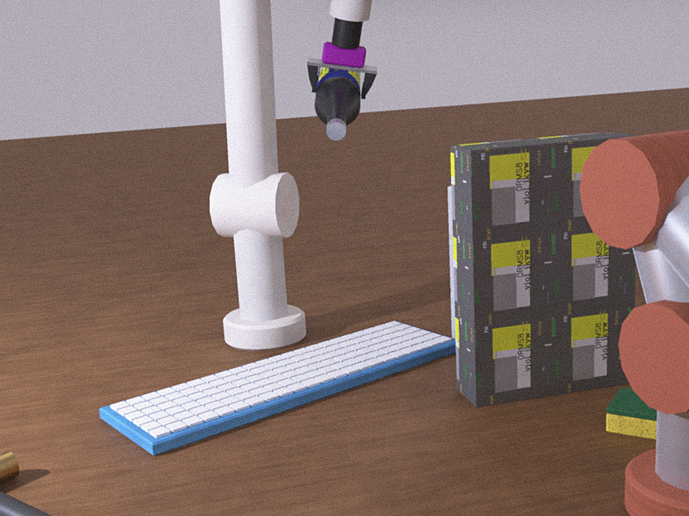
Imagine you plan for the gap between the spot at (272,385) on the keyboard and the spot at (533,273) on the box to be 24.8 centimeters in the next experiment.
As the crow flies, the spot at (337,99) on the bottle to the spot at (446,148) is 194.5 centimeters.
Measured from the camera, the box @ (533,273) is 94.8 centimeters away.
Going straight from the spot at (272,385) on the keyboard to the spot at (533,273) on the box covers 31.5 centimeters.
